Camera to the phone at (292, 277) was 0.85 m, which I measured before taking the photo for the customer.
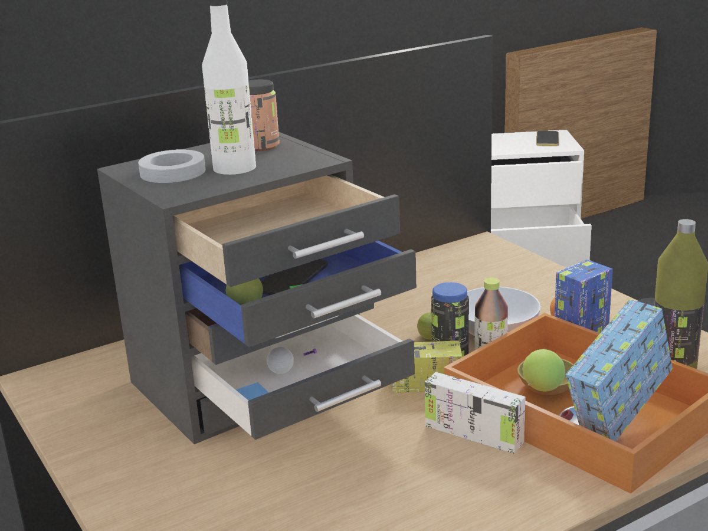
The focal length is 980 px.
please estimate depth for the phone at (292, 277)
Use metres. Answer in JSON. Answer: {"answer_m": 0.85}
